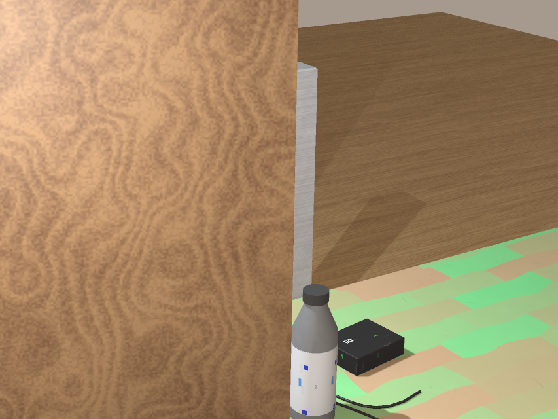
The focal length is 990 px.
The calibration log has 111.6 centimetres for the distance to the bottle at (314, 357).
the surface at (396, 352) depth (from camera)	129.7 centimetres
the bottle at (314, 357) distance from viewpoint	111.6 centimetres
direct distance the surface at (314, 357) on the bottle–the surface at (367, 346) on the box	17.5 centimetres
